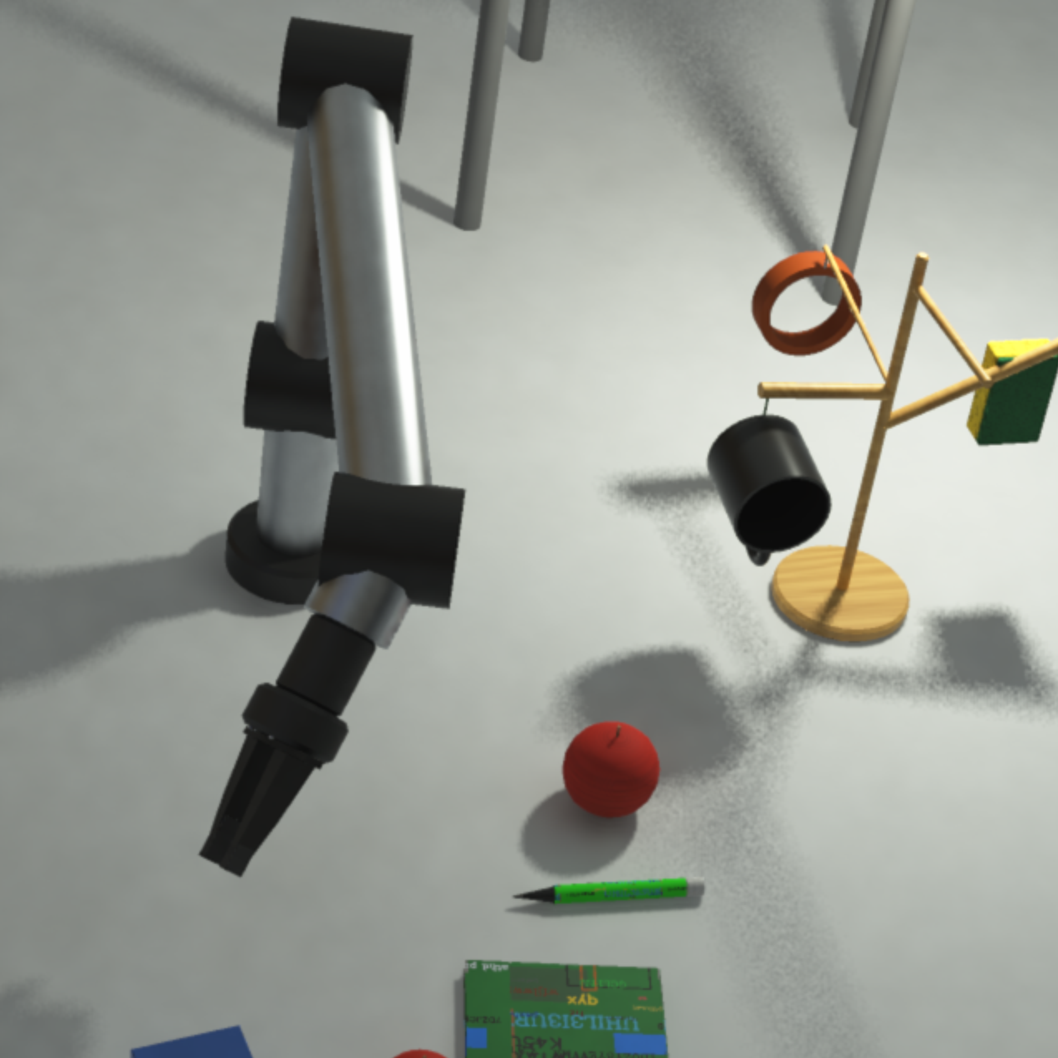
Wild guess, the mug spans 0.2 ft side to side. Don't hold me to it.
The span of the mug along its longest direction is 0.4 ft.
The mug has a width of 0.3 ft.
